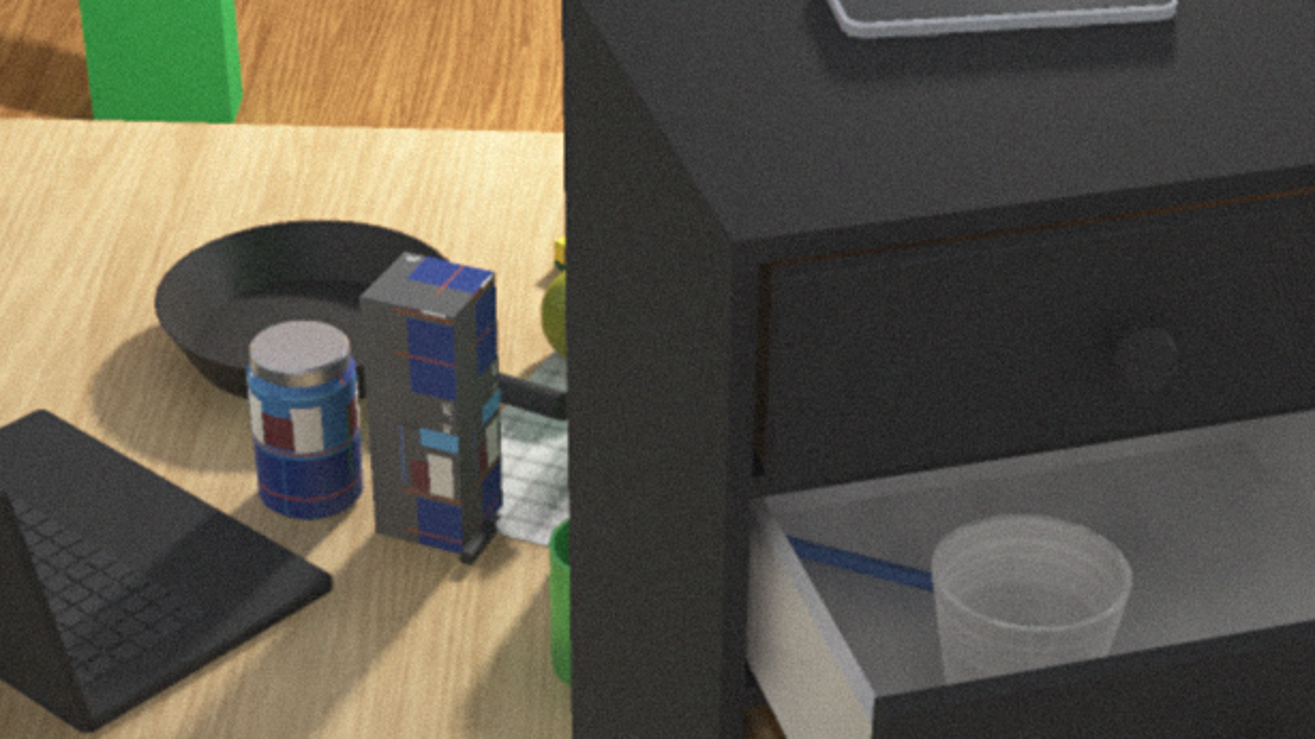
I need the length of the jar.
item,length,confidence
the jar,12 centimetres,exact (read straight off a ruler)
12 centimetres.

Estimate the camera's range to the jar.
162 centimetres.

